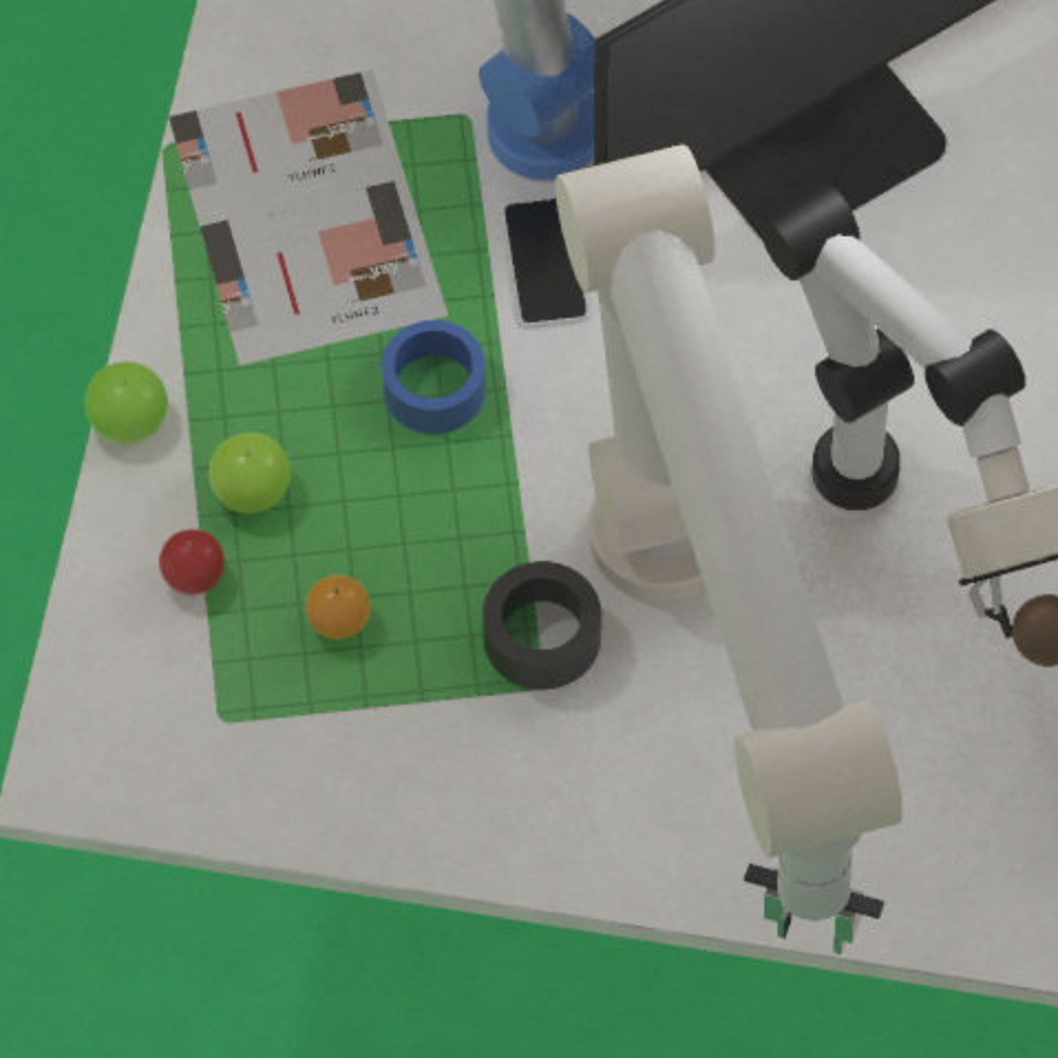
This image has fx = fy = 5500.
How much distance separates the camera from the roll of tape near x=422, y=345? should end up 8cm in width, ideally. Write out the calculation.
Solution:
True size ≈ 9.8 cm
Edges: (383, 377), (484, 377)
Apparent size = 484 - 383 = 101 px
Depth = focal length * true size / apparent size = 5500 * 9.8 / 101 = 533.7 cm
